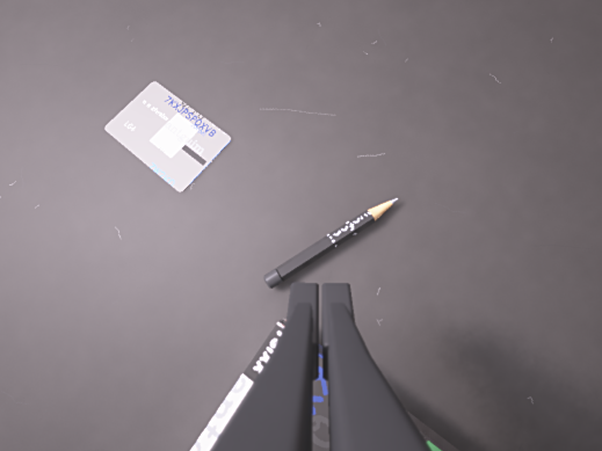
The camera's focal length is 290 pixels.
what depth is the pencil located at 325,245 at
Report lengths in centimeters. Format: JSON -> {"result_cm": 18.1}
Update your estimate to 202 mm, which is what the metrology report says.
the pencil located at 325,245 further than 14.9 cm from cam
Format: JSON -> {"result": true}
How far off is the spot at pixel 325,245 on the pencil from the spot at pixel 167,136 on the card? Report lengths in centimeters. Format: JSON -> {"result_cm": 16.1}
